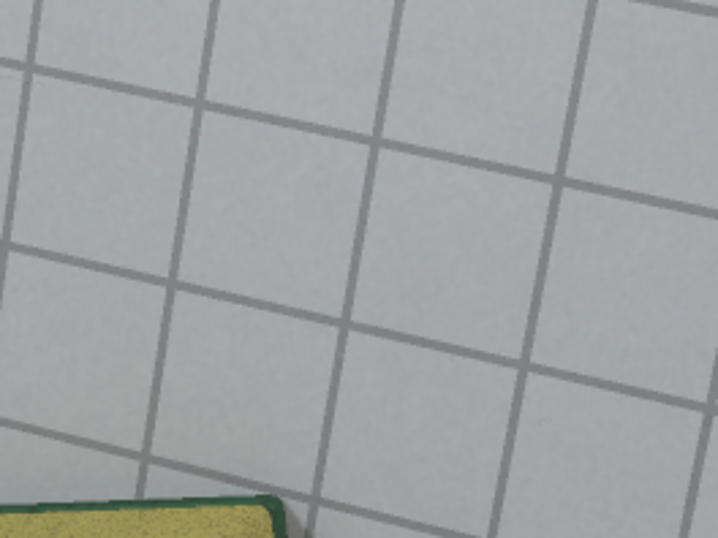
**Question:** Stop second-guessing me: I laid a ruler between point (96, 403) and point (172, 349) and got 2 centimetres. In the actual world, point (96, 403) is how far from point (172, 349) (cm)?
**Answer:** 2 cm

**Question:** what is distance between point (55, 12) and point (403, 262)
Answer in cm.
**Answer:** 8.3 cm

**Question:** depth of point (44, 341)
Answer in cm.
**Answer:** 32.8 cm

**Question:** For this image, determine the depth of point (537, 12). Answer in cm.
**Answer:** 28.7 cm

